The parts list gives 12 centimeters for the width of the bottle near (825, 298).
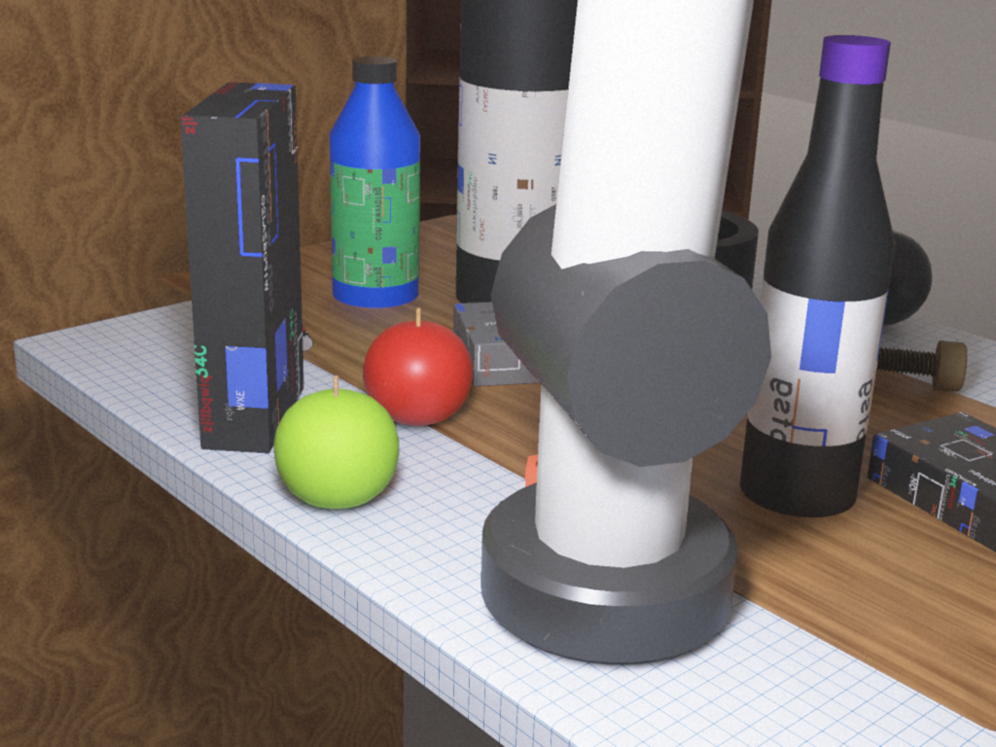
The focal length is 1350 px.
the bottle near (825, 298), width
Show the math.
Physical size: about 12.0 cm, as given
No estimate is needed, so the answer is 12.0 cm.
